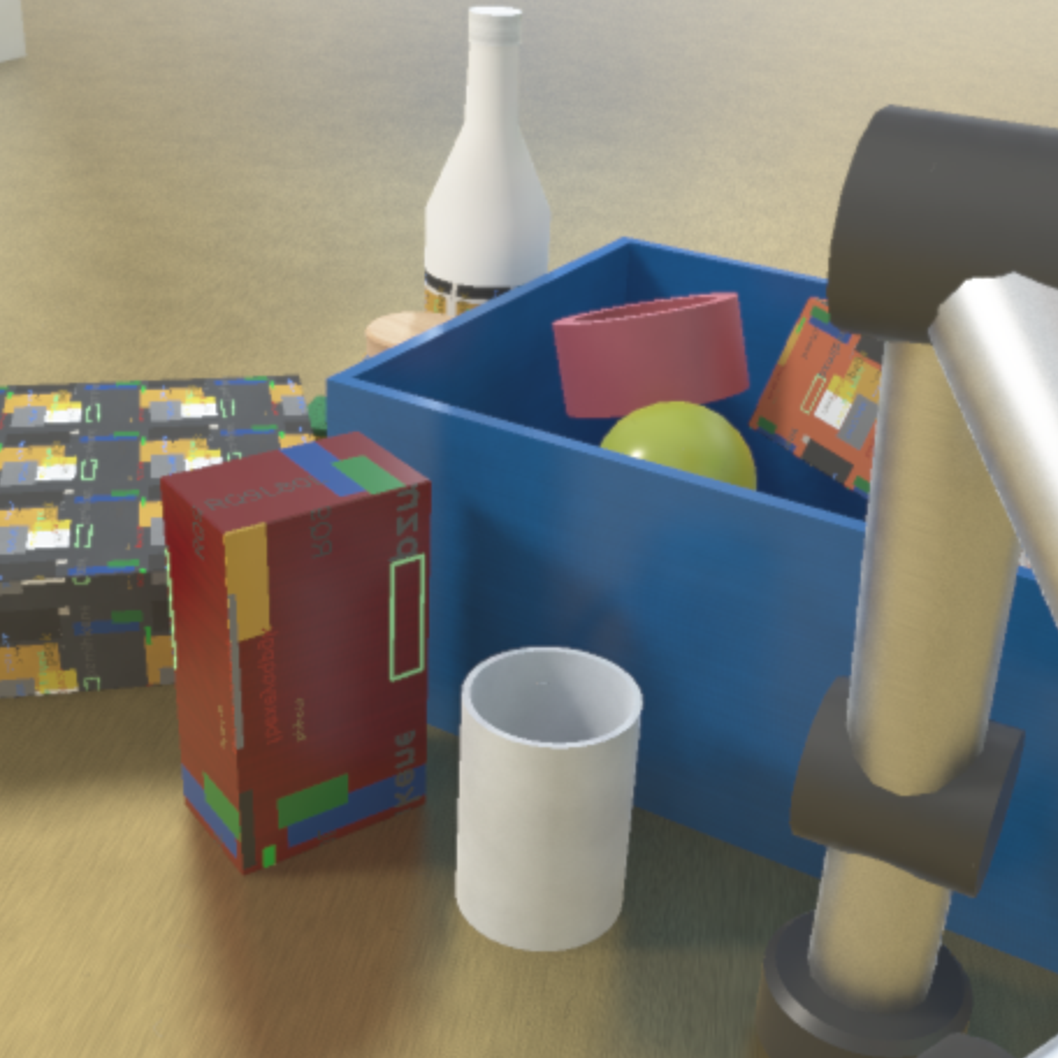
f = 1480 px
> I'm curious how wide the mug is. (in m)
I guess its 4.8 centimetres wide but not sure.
0.067 m.
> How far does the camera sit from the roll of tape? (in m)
0.735 m.
